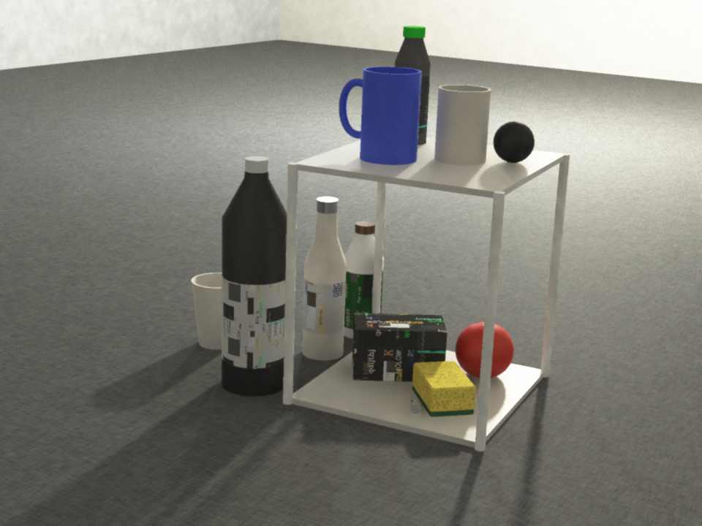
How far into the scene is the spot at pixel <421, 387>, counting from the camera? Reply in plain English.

Looks like 1.46 metres.

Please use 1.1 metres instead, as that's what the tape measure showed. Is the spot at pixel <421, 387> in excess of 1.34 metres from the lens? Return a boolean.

false

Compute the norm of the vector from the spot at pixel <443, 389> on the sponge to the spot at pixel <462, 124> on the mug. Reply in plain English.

Straight line: 0.25 metres.

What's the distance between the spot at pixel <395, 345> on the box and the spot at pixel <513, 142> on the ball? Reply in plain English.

0.24 metres

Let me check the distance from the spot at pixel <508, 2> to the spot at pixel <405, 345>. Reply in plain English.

It comes to 3.02 metres.

